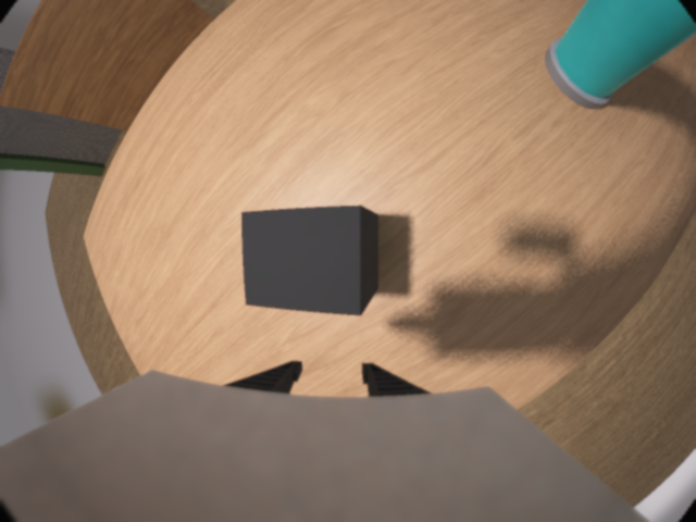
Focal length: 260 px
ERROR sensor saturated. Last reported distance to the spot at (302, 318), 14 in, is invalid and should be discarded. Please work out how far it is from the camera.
11 in
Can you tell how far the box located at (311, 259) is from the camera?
7 in
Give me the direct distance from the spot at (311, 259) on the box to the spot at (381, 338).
5 in
